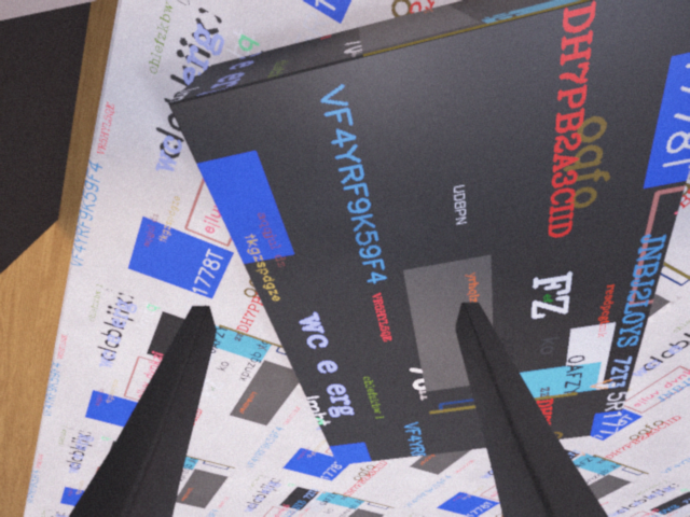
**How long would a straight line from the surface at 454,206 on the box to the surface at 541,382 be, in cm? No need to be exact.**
12

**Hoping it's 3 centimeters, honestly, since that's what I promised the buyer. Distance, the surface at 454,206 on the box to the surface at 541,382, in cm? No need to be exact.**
12

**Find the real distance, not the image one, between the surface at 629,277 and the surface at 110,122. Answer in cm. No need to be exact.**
24

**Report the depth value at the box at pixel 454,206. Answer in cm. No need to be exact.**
16

